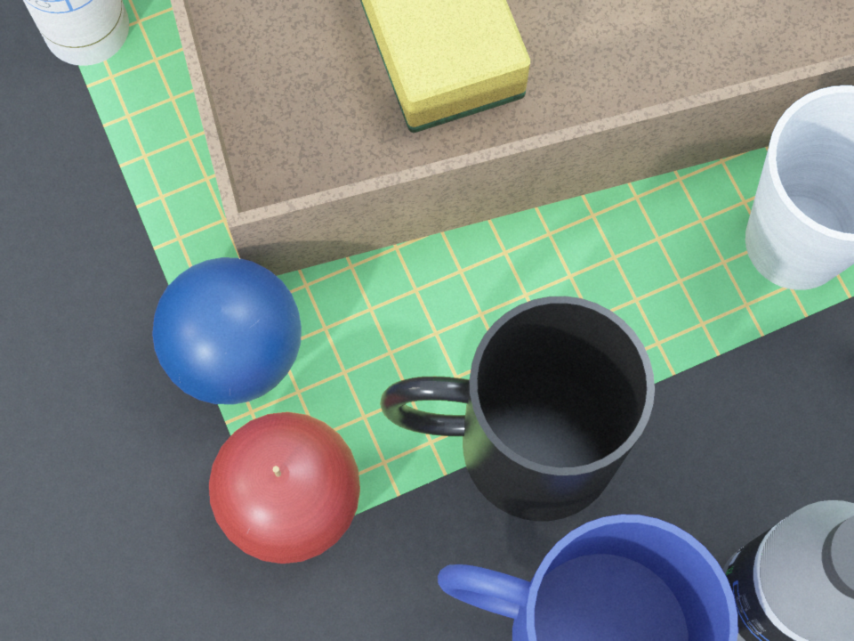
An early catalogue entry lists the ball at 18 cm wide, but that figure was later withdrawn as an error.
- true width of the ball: 6.5 cm
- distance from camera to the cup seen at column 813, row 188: 69.1 cm
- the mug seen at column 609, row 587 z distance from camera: 64.6 cm
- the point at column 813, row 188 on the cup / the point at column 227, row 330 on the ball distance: 29 cm
